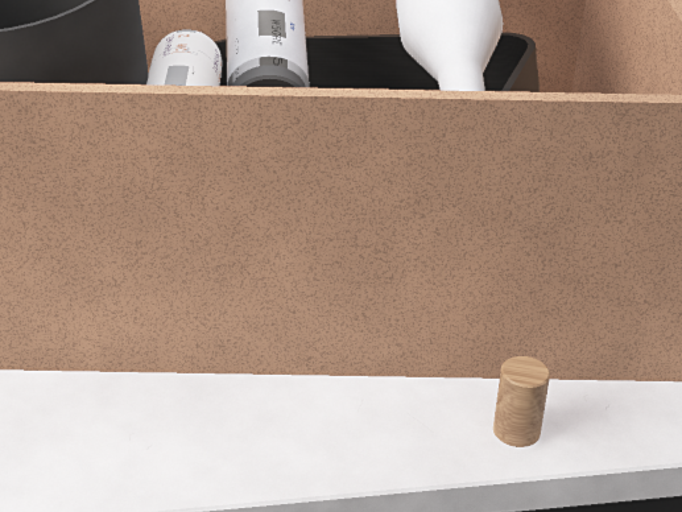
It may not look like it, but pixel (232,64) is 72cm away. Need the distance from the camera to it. 72cm
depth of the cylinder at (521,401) 63cm
